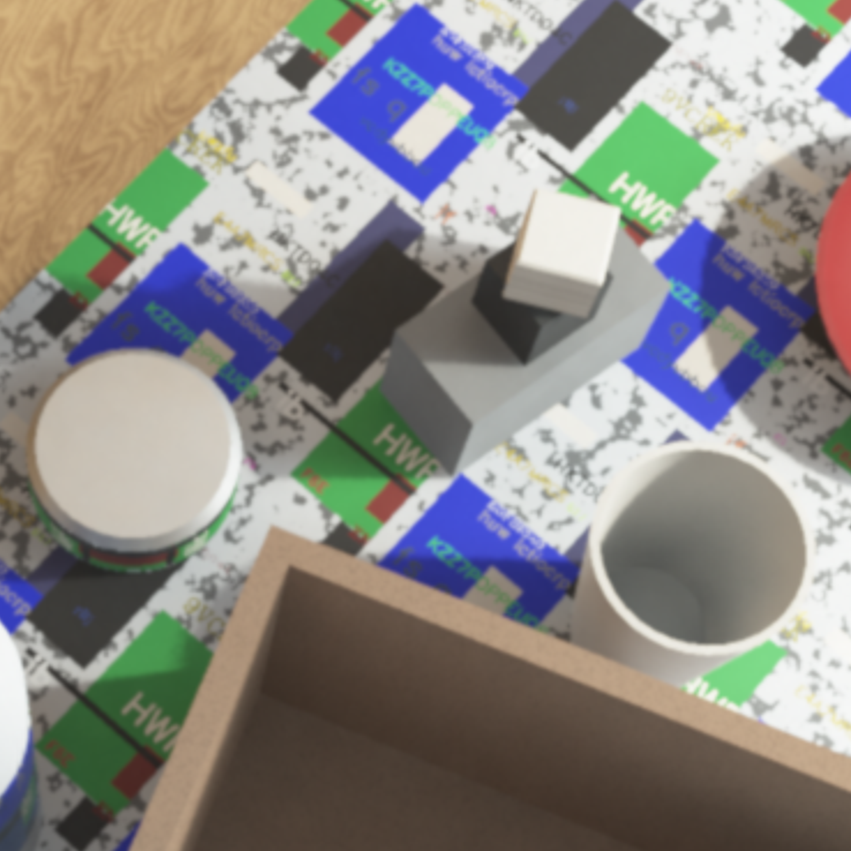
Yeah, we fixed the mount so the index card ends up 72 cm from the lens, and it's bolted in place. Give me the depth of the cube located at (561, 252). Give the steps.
True size ≈ 3.3 cm
Endpoints: (517, 241), (606, 264)
Size in the image = √((606 - 517)² + (264 - 241)²) = 92 px
Focal length ≈ 2380 px
Depth = focal length · true size / size in the image = 2380 · 3.3 / 92 = 85.4 cm
